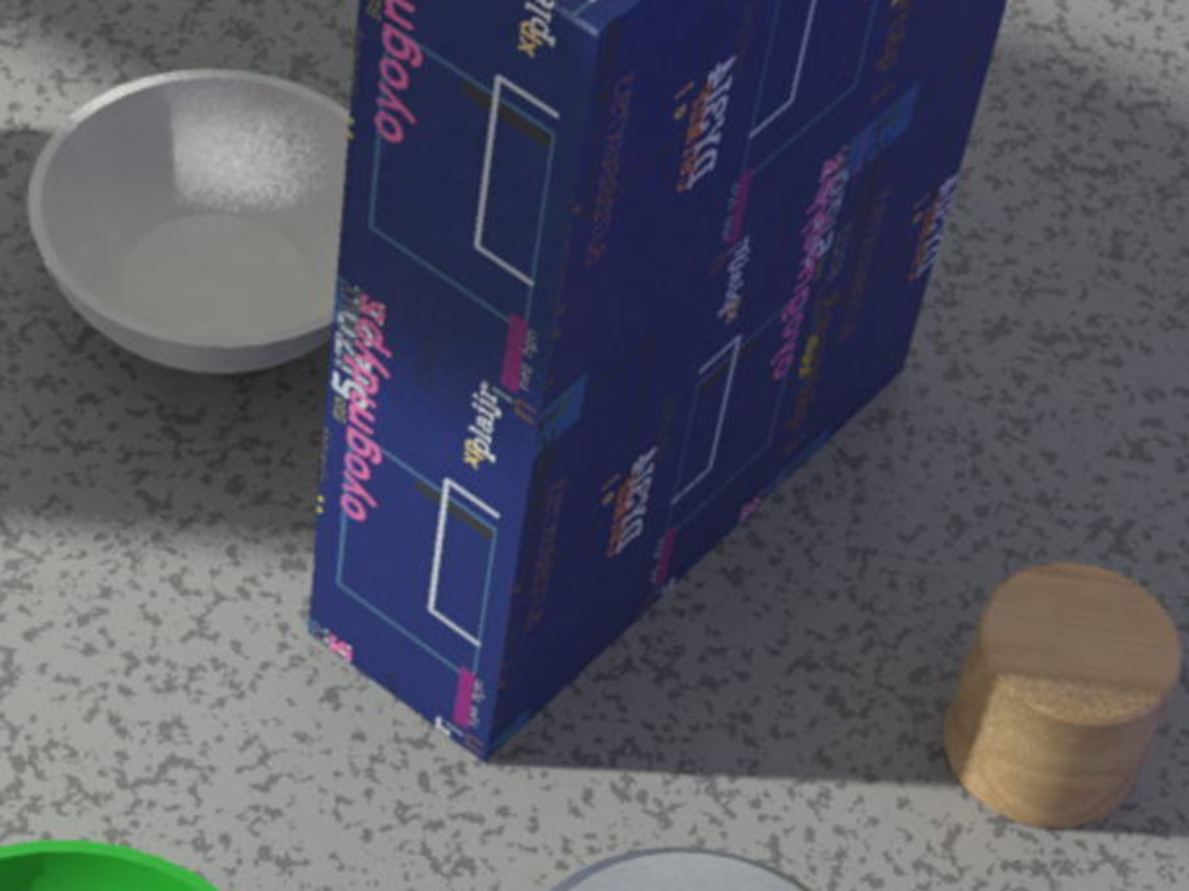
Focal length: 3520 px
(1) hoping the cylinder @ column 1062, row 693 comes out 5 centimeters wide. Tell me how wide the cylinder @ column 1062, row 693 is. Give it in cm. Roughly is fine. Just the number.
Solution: 4
